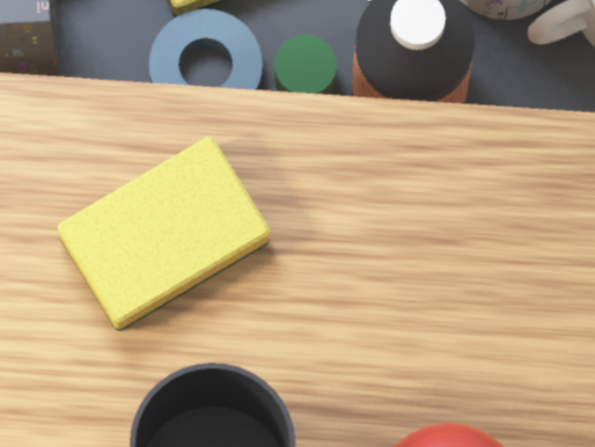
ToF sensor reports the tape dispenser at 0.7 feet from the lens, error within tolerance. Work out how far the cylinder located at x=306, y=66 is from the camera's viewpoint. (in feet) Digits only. 10.5
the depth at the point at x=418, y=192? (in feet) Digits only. 10
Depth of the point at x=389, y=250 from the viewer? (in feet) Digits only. 10
